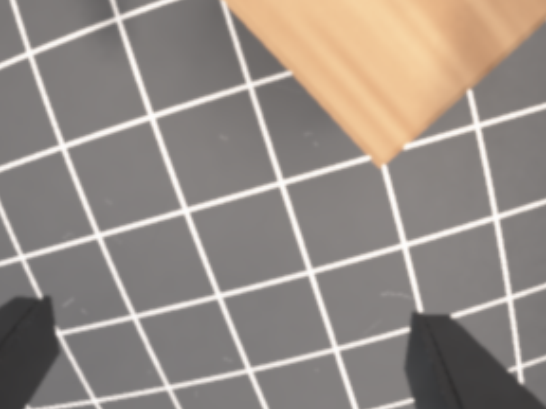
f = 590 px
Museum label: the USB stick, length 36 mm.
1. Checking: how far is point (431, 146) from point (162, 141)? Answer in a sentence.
In the real scene, point (431, 146) and point (162, 141) are separated by 71 mm, point to point.
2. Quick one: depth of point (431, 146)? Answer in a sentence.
Relative to the camera, point (431, 146) sits at a depth of 149 mm.
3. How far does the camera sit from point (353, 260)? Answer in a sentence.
In camera coordinates, point (353, 260) has a depth of 161 mm.
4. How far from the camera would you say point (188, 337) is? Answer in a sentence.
In camera coordinates, point (188, 337) has a depth of 171 mm.
